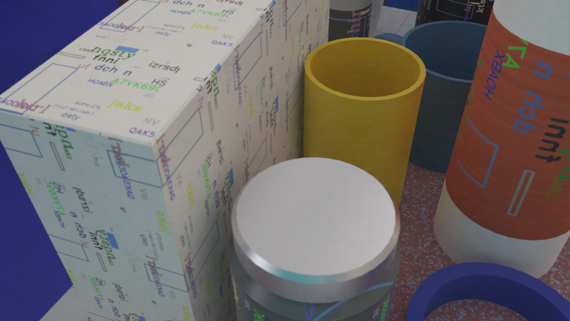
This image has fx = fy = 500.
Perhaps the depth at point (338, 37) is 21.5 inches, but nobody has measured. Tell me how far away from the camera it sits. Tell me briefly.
I'd say 16.6 inches.

